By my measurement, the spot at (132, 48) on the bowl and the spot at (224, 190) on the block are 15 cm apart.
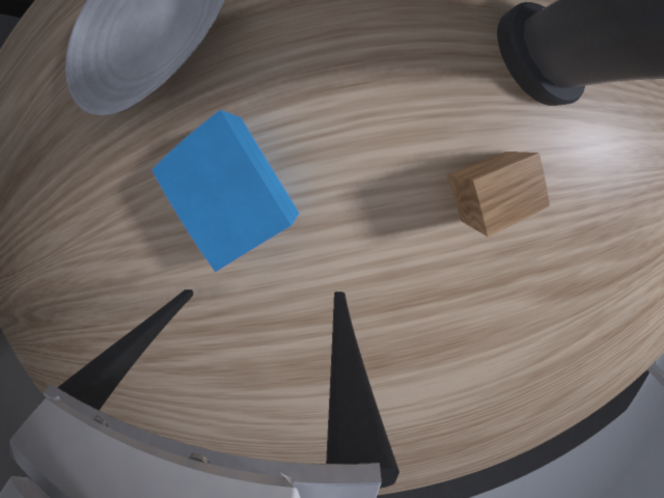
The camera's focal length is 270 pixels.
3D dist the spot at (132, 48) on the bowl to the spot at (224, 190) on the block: 15 cm
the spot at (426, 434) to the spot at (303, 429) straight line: 14 cm
